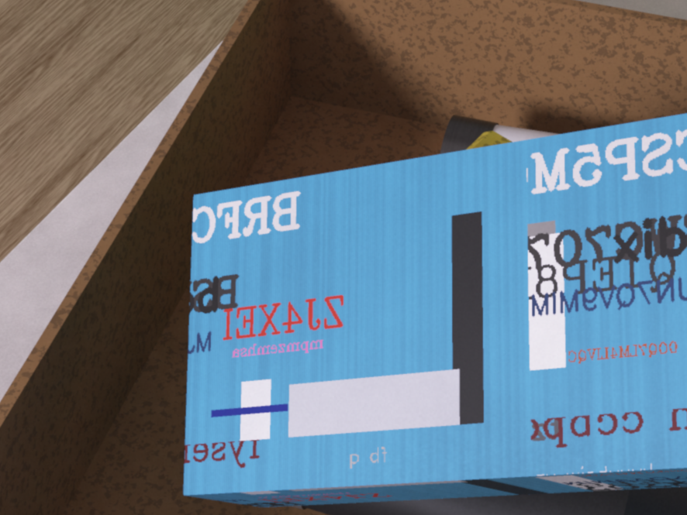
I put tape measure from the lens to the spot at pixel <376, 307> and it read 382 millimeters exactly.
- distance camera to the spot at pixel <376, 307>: 382 millimeters.
